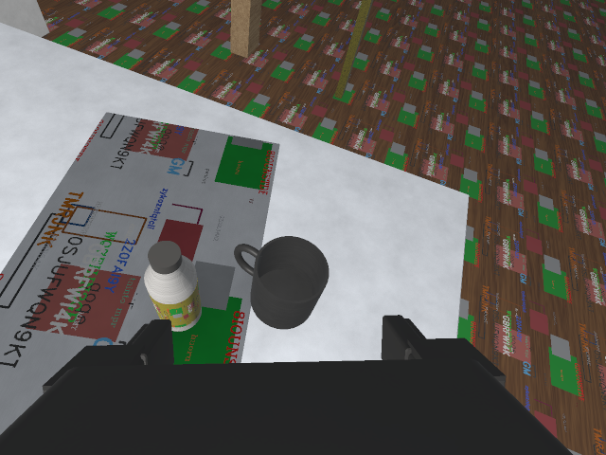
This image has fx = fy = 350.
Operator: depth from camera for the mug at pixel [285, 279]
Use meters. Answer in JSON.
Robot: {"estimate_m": 0.494}
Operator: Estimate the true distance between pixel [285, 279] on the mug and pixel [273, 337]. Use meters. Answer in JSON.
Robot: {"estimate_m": 0.084}
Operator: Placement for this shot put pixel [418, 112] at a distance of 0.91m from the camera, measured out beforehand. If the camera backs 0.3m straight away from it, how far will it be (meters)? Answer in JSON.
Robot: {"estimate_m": 1.21}
